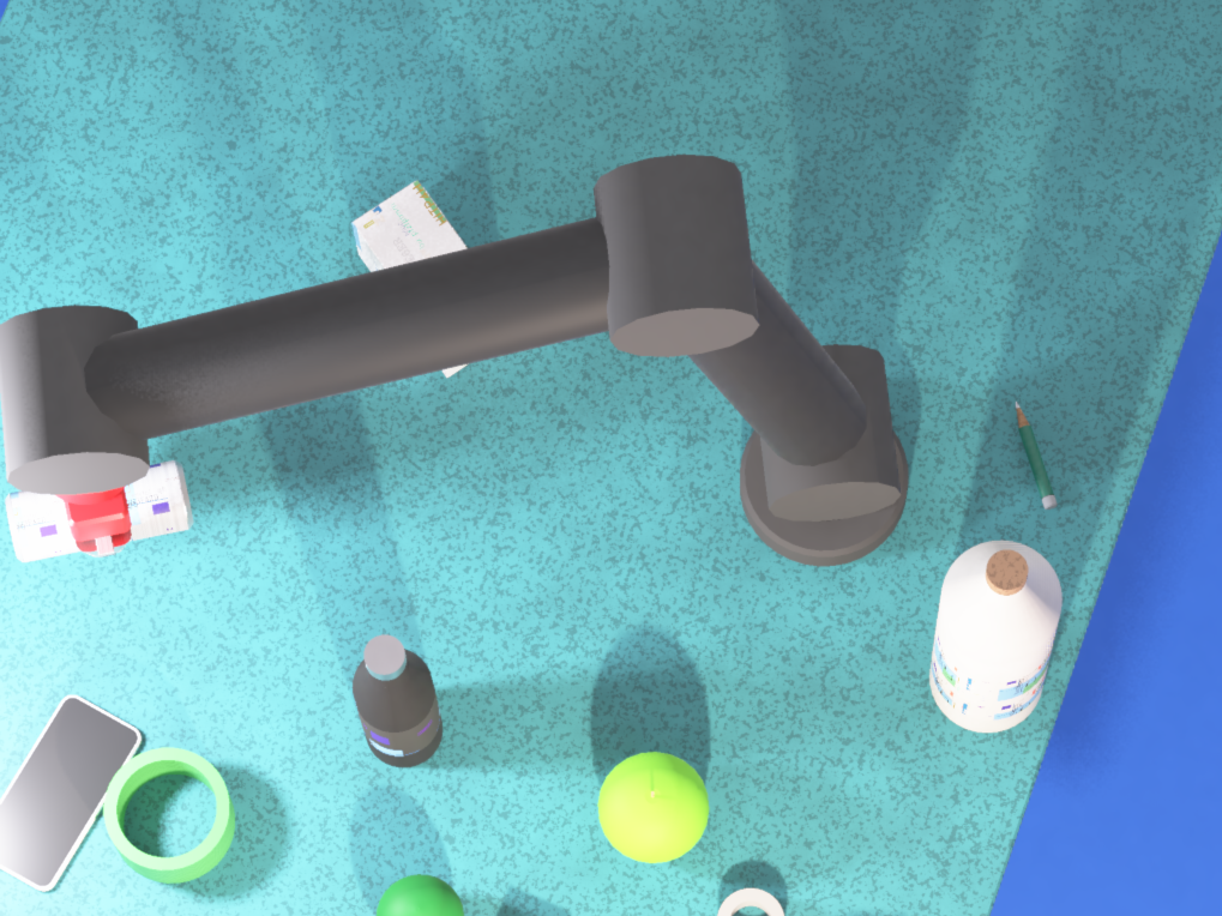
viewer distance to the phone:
392 cm
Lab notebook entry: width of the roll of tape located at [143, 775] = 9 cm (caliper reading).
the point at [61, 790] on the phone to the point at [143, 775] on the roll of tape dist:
6 cm
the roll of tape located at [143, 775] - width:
9 cm
